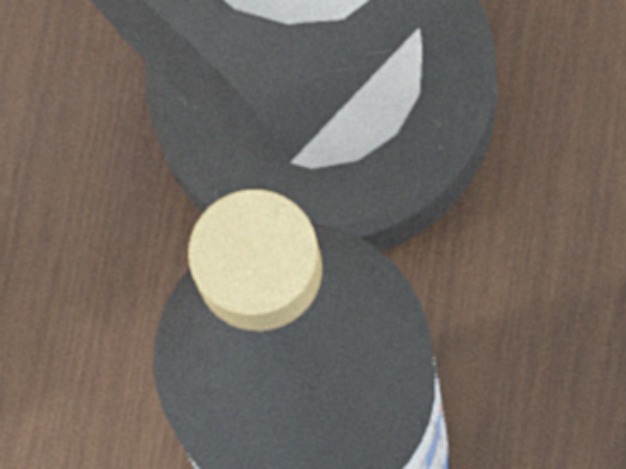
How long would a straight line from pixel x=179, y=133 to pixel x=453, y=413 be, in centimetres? 13 cm.
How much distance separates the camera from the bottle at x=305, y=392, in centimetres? 76.7 cm.
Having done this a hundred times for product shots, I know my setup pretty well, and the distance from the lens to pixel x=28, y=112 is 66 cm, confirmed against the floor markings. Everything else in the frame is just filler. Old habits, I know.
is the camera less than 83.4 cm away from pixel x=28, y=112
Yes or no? Yes.
